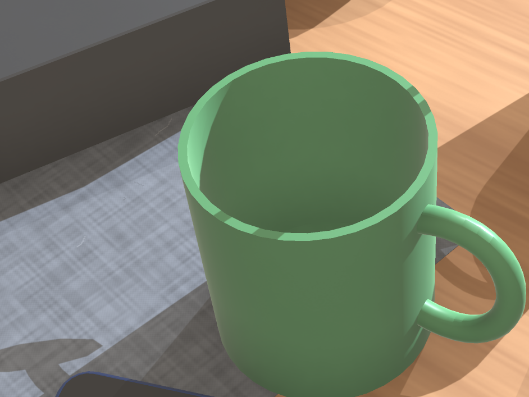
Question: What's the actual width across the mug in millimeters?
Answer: About 86 mm.

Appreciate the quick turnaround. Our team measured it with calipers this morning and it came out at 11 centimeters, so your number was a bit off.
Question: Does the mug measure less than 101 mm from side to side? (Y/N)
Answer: N.

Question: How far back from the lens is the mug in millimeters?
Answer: About 561 mm.

